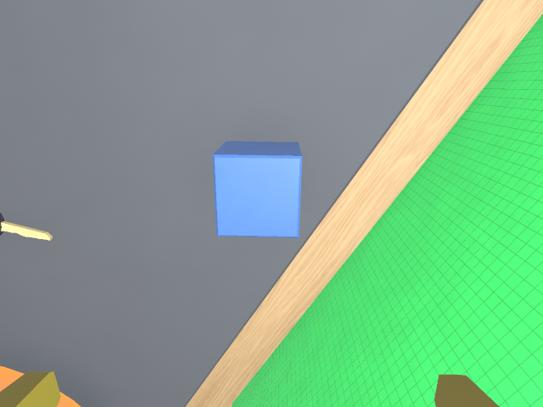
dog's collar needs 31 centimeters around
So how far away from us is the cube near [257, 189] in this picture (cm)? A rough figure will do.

16 centimeters.

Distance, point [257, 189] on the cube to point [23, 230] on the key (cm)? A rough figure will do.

16 centimeters.

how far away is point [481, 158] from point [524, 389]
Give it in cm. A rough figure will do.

43 centimeters.

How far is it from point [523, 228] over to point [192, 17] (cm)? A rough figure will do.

54 centimeters.

